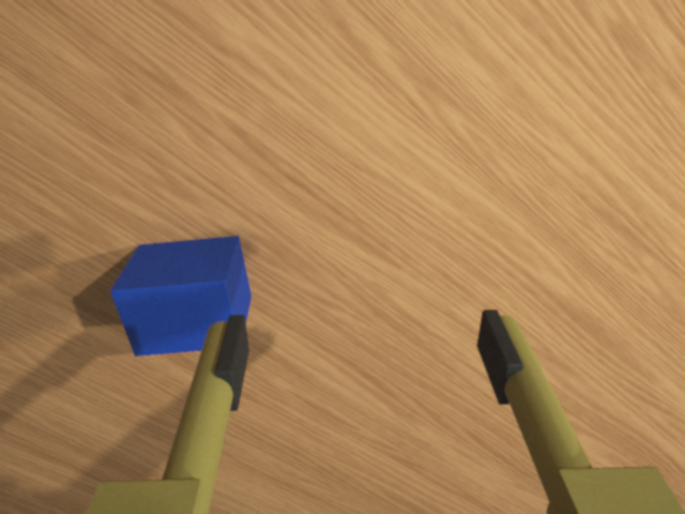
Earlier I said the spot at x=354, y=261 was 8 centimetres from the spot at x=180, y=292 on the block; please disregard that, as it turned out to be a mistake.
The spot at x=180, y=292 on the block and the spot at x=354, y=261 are 9 centimetres apart.
